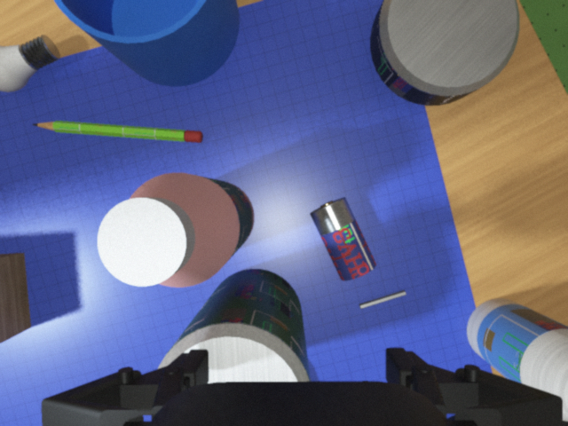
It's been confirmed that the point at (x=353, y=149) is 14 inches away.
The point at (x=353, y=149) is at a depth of 14 inches.
